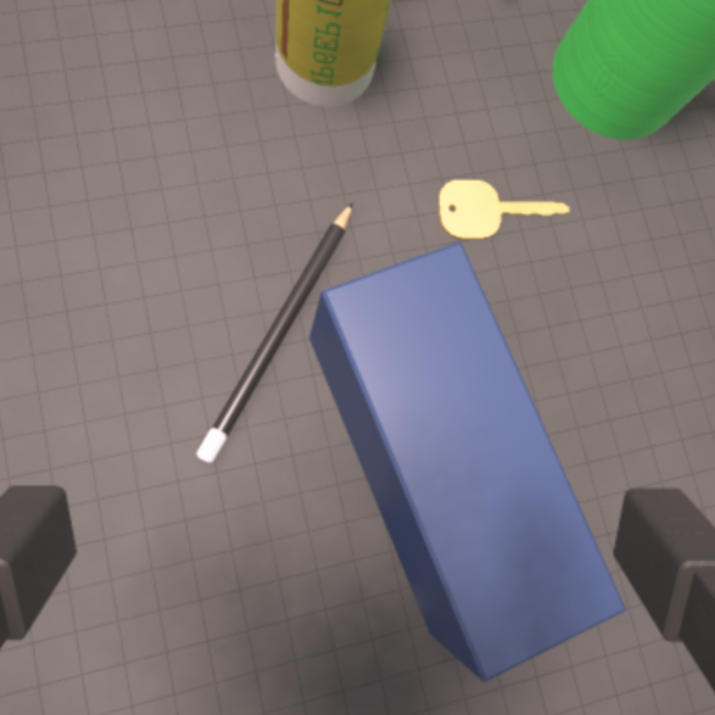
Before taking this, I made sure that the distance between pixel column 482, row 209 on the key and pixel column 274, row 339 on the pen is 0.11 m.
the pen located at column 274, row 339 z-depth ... 0.25 m
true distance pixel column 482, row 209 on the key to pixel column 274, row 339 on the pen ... 0.11 m
